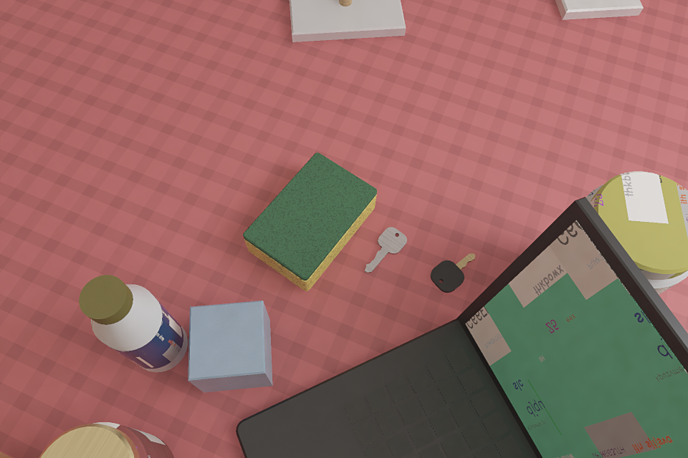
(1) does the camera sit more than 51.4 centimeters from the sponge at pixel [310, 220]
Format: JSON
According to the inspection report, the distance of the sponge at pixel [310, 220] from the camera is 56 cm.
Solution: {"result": true}
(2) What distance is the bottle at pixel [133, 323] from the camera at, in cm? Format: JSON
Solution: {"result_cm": 42.6}
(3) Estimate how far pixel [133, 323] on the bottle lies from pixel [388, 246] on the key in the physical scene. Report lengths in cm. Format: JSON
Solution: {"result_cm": 27.3}
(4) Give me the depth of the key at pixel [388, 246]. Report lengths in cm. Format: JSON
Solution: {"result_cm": 58.9}
